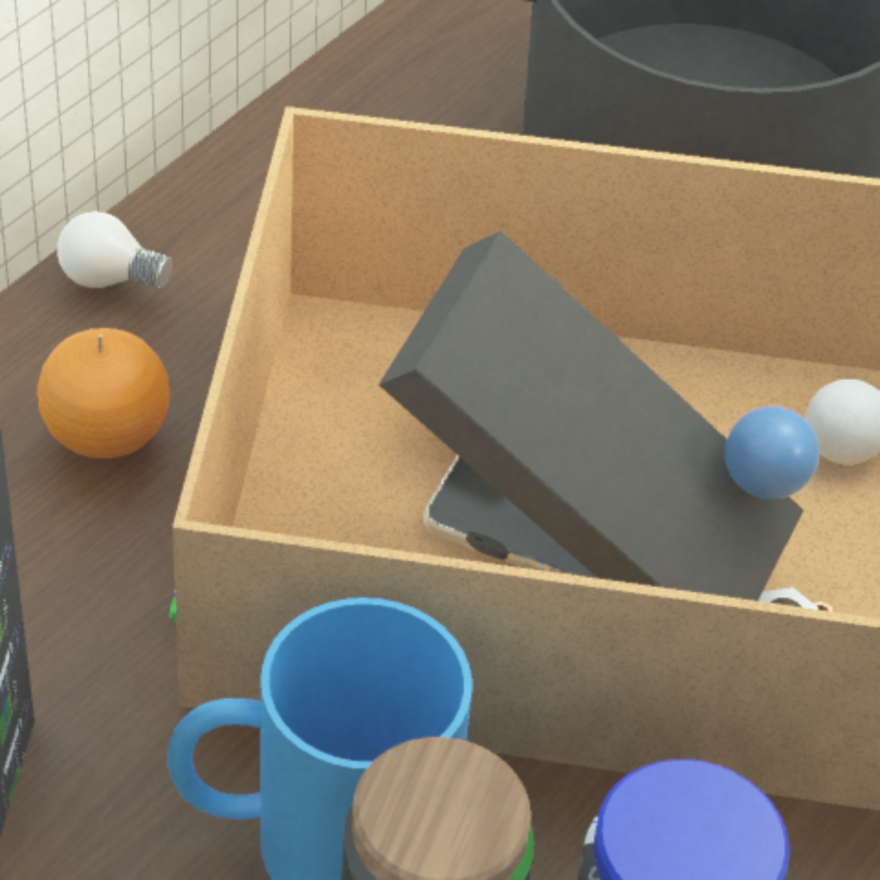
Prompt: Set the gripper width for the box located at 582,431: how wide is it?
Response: About 0.084m

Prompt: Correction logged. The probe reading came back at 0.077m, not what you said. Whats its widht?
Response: 0.077m

